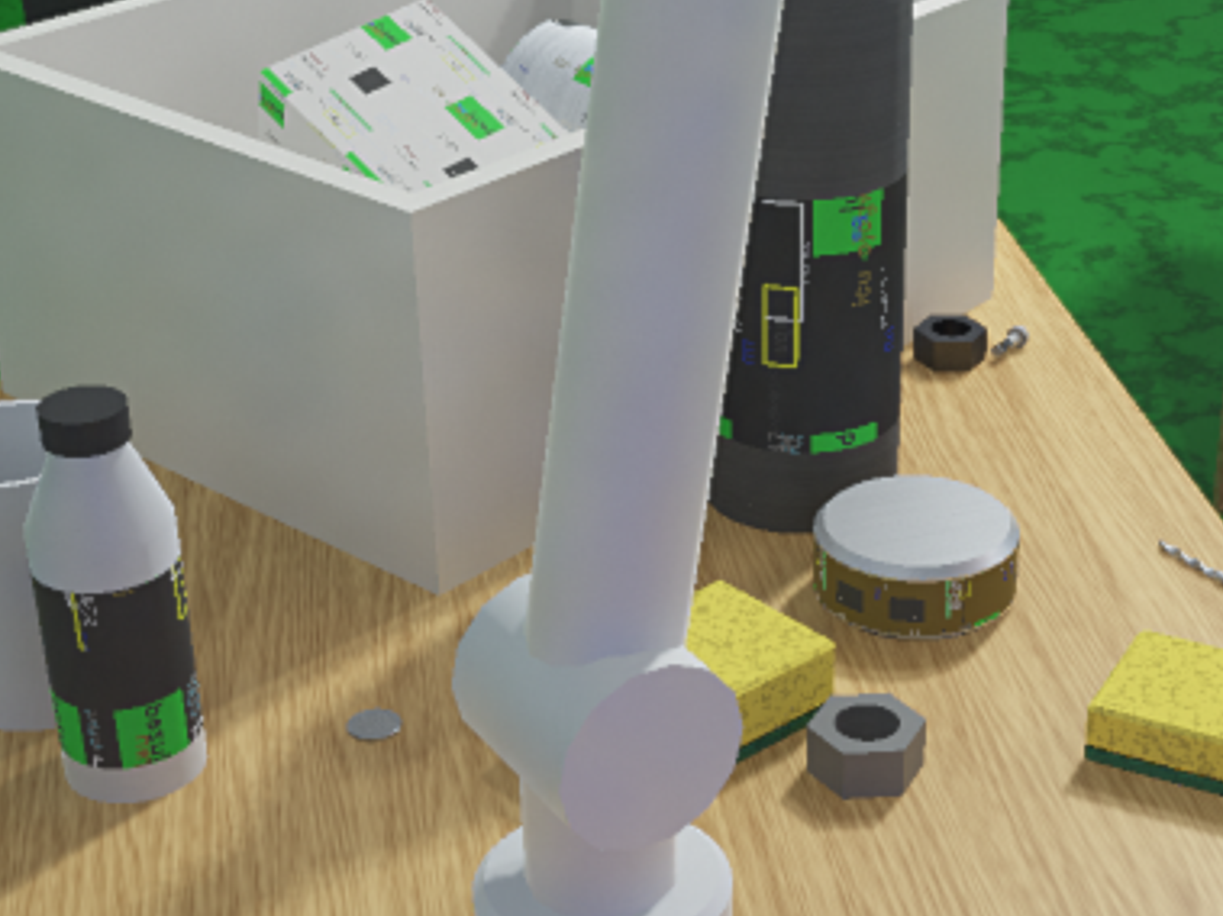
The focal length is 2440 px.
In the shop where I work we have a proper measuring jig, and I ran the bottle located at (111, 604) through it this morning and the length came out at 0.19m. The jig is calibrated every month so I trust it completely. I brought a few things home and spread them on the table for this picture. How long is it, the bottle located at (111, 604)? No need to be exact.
0.19m
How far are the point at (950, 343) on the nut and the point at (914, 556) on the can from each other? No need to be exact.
0.31m
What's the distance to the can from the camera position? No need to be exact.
1.22m
